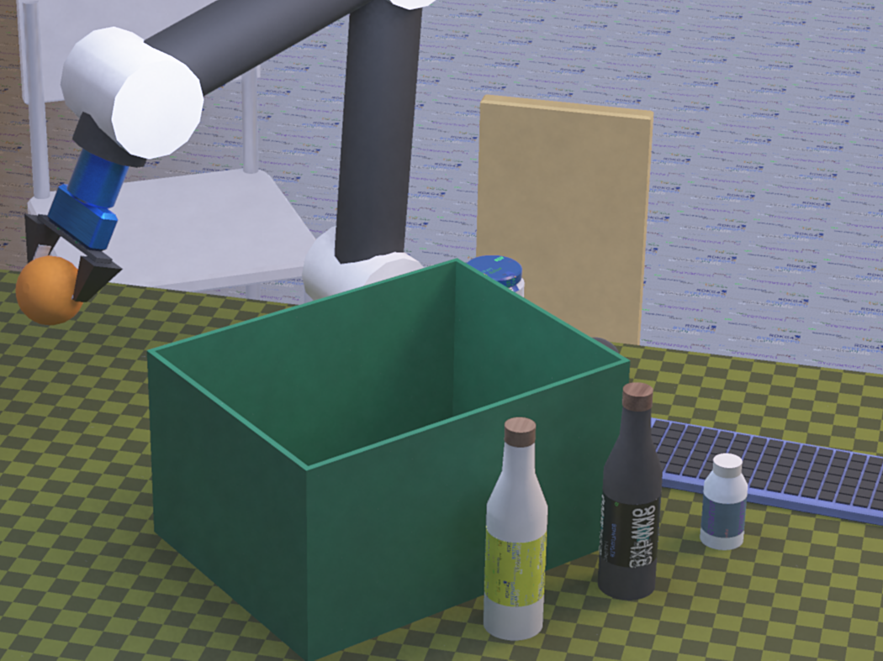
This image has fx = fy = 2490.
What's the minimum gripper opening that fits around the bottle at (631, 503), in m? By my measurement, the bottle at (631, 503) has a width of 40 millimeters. 0.04 m
